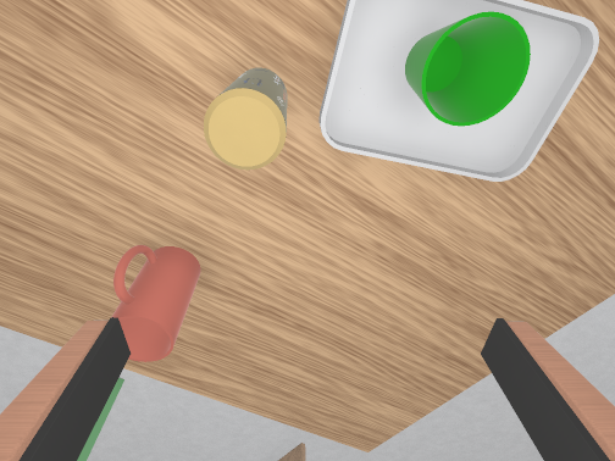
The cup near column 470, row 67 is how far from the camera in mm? Looks like 283 mm.
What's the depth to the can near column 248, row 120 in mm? I'd estimate 188 mm.
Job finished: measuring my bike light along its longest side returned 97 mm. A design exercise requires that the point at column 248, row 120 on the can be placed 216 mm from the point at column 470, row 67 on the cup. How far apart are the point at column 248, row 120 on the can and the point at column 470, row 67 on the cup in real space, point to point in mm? Around 224 mm, point to point.
